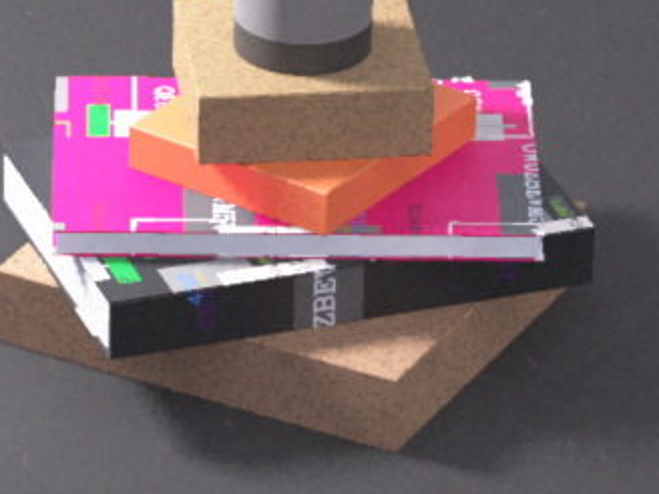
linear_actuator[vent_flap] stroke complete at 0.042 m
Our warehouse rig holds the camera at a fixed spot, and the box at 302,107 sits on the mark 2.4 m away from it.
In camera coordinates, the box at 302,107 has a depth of 2.4 m.
